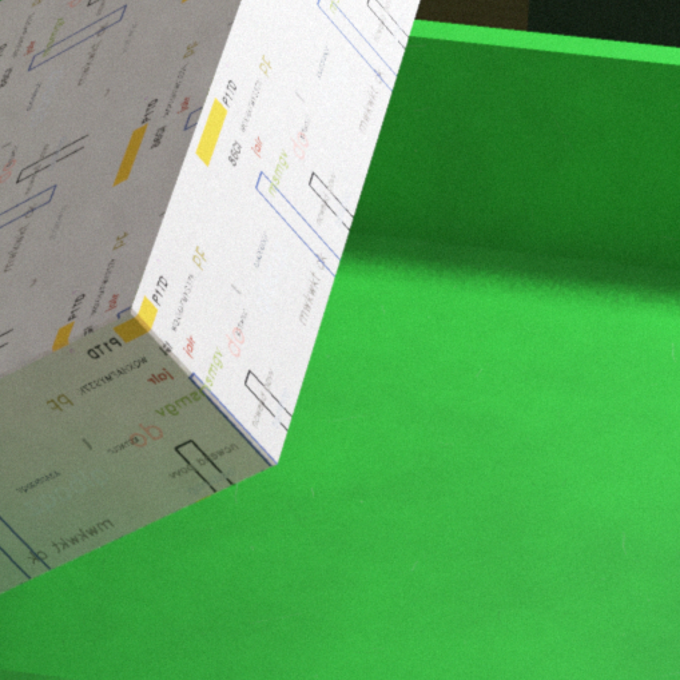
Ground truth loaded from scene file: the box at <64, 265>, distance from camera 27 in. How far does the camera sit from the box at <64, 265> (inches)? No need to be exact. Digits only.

27

